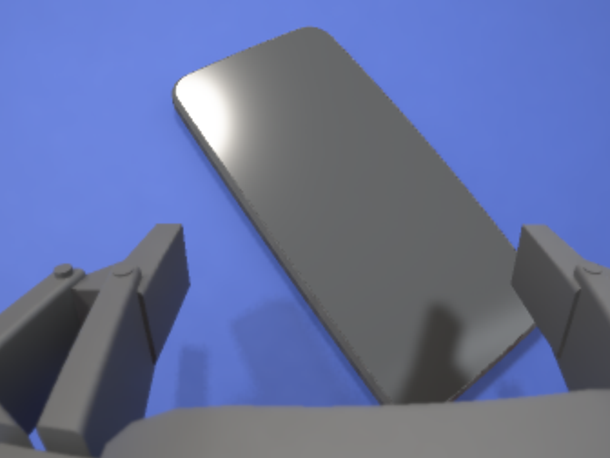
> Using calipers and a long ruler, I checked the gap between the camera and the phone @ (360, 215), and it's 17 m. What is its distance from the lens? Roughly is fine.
That 17 m doesn't fit this picture. I'd estimate 17 cm.
